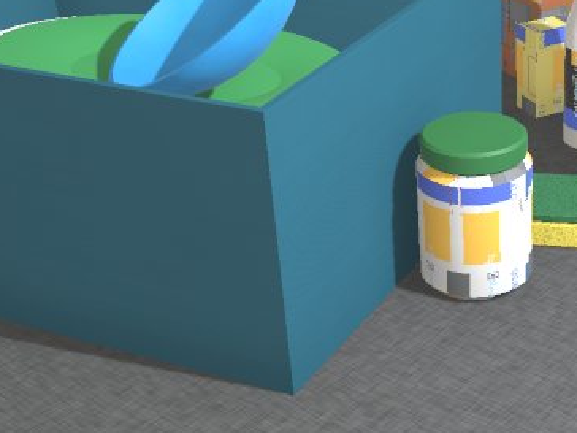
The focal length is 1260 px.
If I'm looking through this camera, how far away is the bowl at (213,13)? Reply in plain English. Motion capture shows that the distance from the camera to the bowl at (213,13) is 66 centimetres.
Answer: The answer is 66 centimetres.
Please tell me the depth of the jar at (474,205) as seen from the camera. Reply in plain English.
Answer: 57.7 centimetres.
